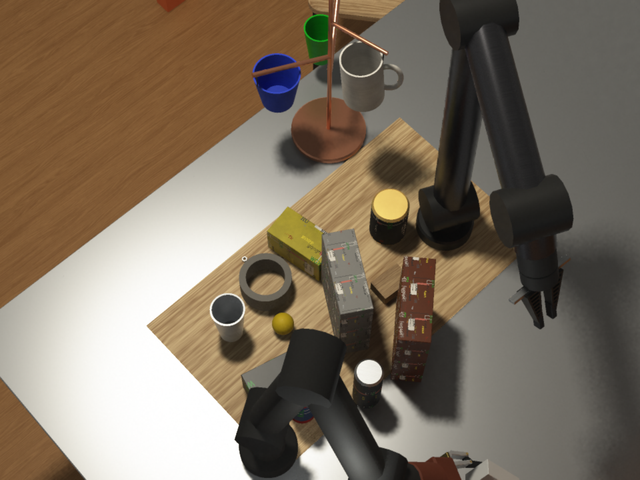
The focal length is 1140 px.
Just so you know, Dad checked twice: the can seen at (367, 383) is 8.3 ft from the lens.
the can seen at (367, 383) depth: 8.3 ft
